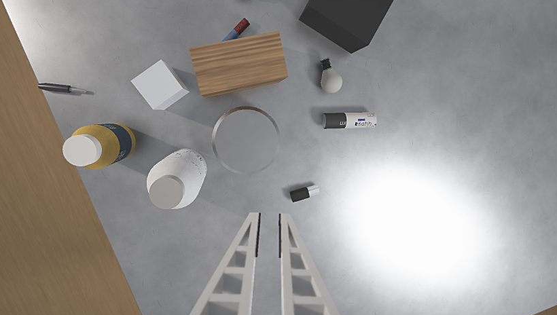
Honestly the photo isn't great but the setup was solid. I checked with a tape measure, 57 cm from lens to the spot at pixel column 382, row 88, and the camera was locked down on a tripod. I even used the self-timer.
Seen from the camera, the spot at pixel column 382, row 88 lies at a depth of 57 cm.
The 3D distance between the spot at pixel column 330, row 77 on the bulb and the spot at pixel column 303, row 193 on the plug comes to 20 cm.
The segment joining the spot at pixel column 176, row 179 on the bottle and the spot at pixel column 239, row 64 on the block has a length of 18 cm.
